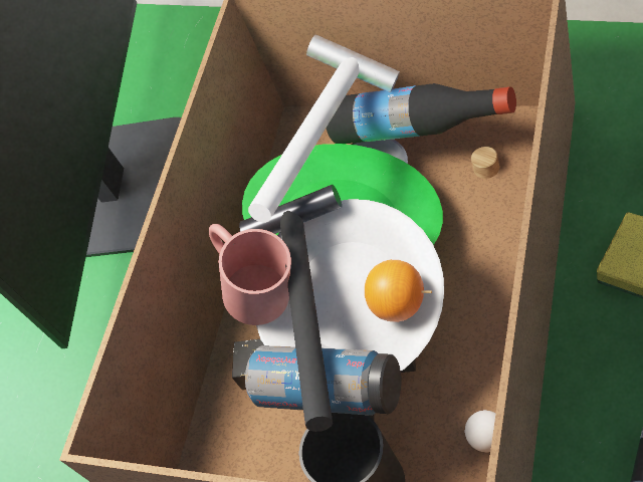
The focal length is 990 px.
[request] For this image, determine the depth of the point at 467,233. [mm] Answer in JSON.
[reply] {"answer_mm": 1183}
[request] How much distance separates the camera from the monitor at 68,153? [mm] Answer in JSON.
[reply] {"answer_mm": 1216}
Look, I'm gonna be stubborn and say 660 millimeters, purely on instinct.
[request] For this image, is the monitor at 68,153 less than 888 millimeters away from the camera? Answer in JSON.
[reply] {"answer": false}
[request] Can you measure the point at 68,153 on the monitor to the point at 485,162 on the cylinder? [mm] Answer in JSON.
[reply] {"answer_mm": 511}
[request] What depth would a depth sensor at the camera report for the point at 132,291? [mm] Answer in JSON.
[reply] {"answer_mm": 1012}
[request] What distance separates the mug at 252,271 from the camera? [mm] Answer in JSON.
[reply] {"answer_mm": 1062}
